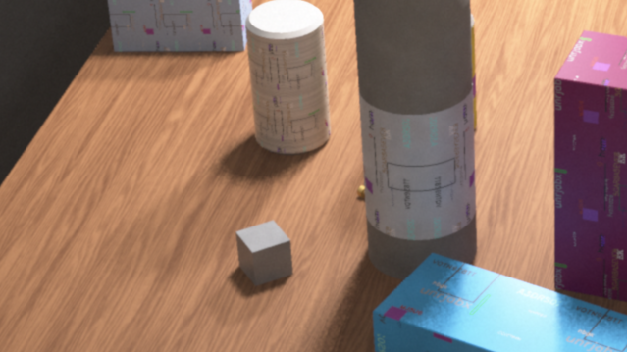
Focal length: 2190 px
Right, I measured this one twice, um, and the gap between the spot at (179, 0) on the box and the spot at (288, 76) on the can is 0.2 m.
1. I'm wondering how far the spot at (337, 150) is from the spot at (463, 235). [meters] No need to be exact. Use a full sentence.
The 3D distance between the spot at (463, 235) and the spot at (337, 150) comes to 0.2 m.
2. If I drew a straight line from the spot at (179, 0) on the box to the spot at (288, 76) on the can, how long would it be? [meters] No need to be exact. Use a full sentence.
A straight line from the spot at (179, 0) on the box to the spot at (288, 76) on the can would be 0.2 m long.
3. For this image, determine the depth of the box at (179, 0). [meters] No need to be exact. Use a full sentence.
The depth of the box at (179, 0) is 1.8 m.
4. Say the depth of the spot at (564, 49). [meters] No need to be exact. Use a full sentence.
The spot at (564, 49) sits 1.8 m from the camera.
